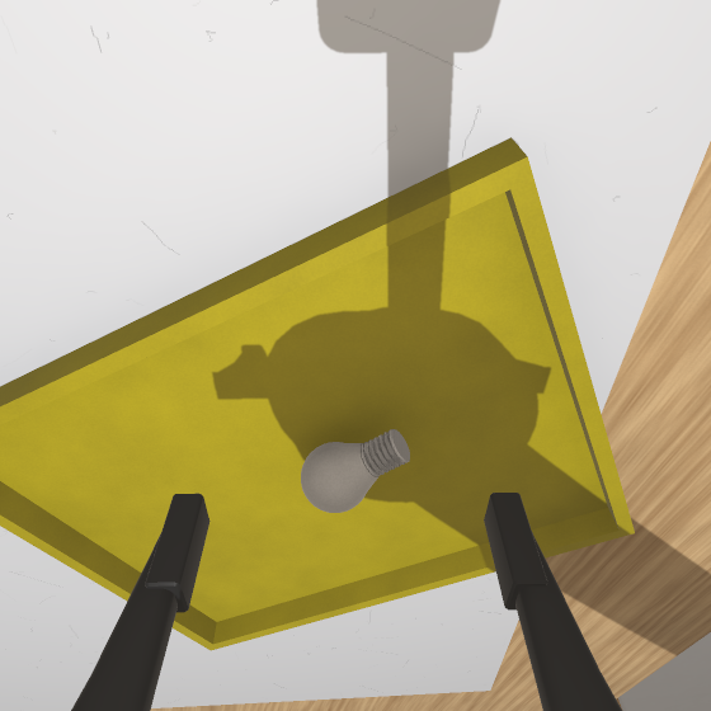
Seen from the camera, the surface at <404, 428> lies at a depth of 0.213 metres.
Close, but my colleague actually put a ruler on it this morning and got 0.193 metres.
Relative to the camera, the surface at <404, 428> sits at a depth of 0.193 metres.
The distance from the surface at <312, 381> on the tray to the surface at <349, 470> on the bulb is 0.032 metres.
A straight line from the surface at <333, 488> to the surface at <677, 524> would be 0.175 metres long.
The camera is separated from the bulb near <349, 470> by 0.178 metres.
